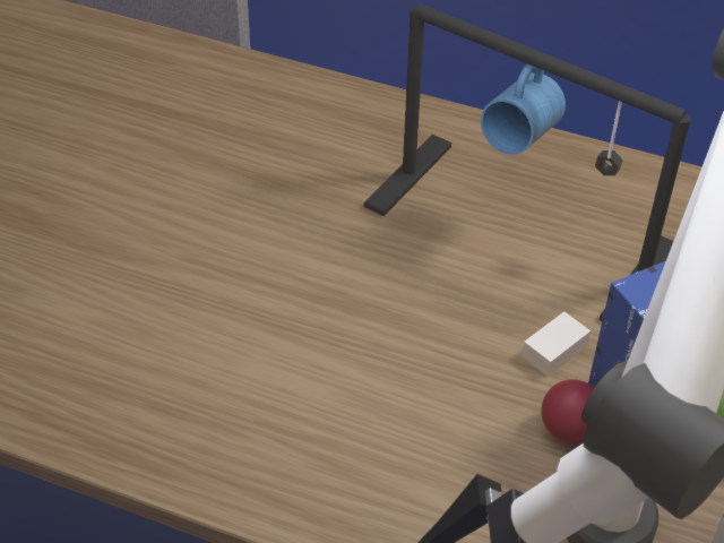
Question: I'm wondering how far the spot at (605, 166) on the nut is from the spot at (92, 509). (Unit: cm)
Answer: About 128 centimetres

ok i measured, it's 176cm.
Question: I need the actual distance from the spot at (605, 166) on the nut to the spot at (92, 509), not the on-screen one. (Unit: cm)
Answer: 176 centimetres

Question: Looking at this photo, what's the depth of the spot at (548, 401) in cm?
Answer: About 183 centimetres

